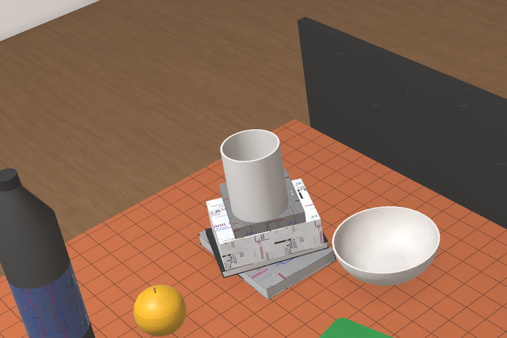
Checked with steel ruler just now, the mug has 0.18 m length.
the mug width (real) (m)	0.11
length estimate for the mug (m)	0.18
